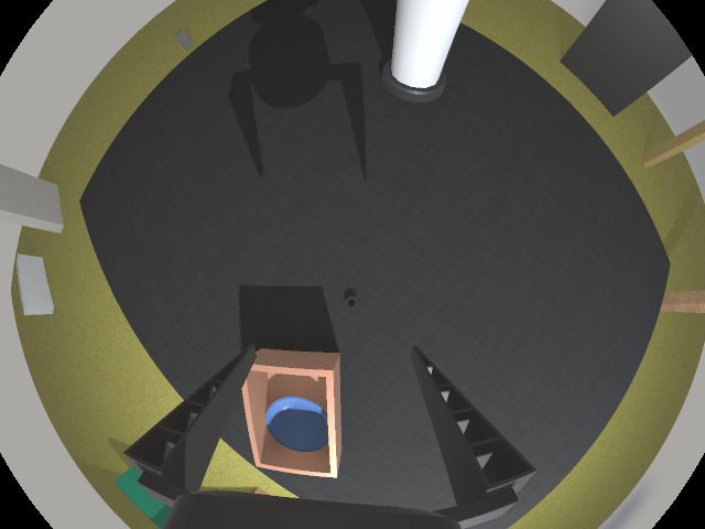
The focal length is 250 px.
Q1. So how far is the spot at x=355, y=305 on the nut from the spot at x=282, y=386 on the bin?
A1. roughly 130 mm

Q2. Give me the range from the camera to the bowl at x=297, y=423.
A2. Approximately 251 mm.

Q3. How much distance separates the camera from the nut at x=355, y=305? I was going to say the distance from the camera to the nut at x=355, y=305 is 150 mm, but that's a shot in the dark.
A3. Depth: 259 mm.

